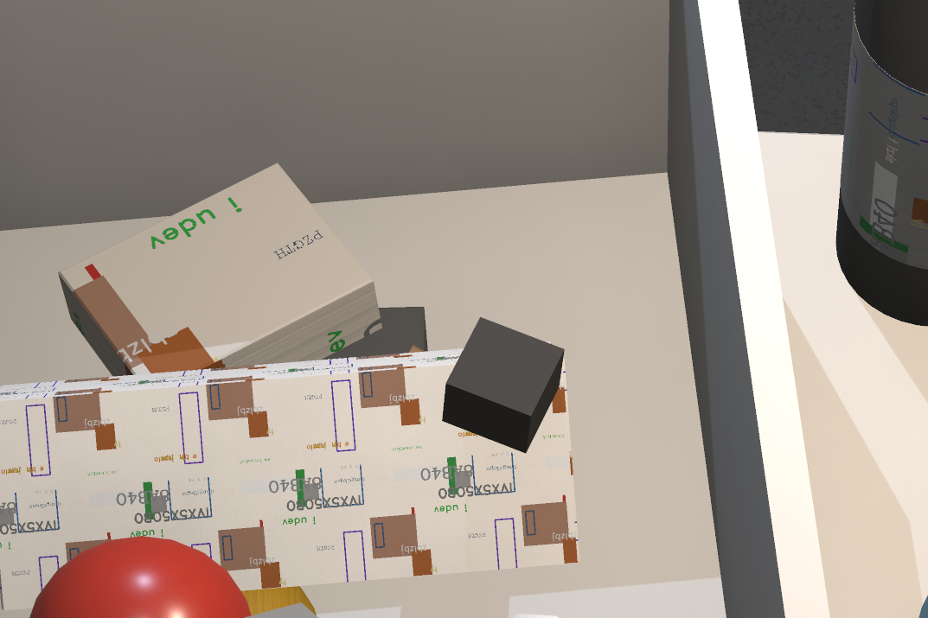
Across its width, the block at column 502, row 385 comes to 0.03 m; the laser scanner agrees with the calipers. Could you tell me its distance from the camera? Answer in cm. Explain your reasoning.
Real size = 3.0 cm (from the question)
Endpoints: (455, 366), (550, 403)
Size in the image = sqrt((550 - 455)**2 + (403 - 366)**2) = 102 px
Focal length ~ 3890 px
Depth = focal length * real size / size in the image = 3890 * 3.0 / 102 = 114.4 cm
